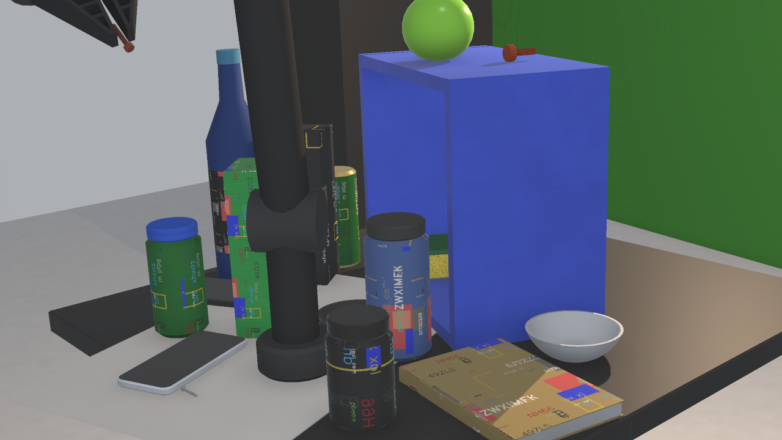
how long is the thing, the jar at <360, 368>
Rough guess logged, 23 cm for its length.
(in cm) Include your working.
Depth ≈ 85.1 cm
Edges: (357, 304), (363, 431)
Size in the image = sqrt((363 - 357)^2 + (431 - 304)^2) = 127 px
Focal length ≈ 950 px
True size = depth * size in the image / focal length = 85.1 * 127 / 950 = 11.4 cm
